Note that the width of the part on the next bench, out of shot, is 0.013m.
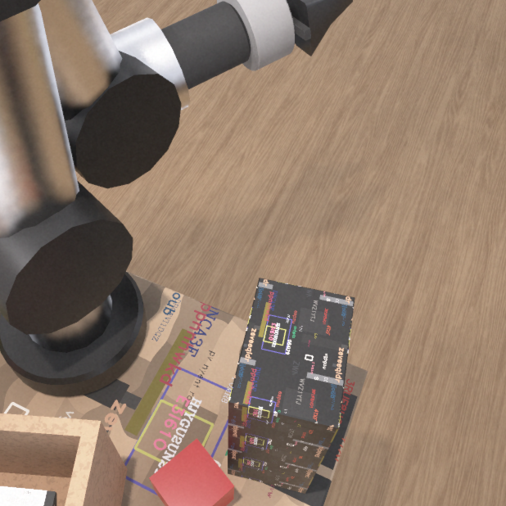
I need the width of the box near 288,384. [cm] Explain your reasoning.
Distance from the camera ≈ 32.2 cm
Edge pixels: (235, 375), (342, 398)
Size in pixels = √((342 - 235)² + (398 - 375)²) = 109 px
Focal length ≈ 550 px
Real size = distance from the camera × size in pixels / focal length = 32.2 × 109 / 550 = 6.4 cm
